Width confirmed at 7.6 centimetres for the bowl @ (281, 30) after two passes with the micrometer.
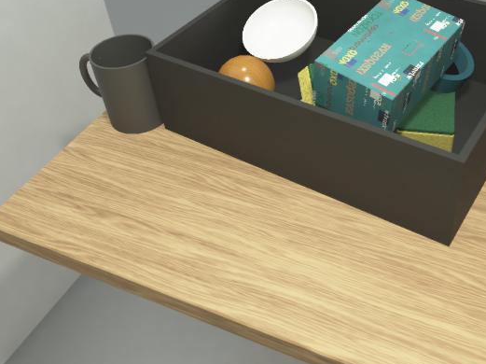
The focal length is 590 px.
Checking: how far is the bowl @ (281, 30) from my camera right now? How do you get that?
Actual span: about 7.6 cm (from the question)
Endpoints: (254, 56), (308, 2)
Span in pixels = sqrt((308 - 254)^2 + (56 - 2)^2) = 76 px
Depth = focal length * actual span / span in pixels = 590 * 7.6 / 76 = 59.0 cm
